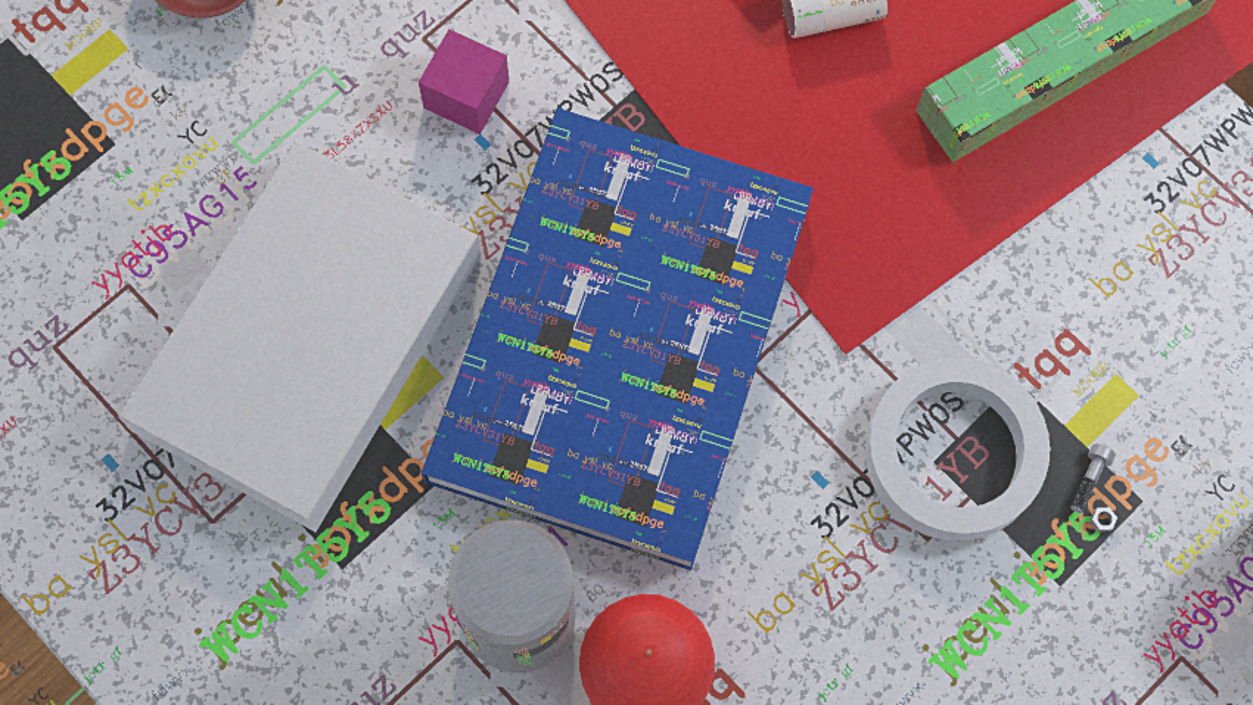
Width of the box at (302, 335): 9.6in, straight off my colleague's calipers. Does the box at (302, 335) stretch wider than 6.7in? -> Yes.
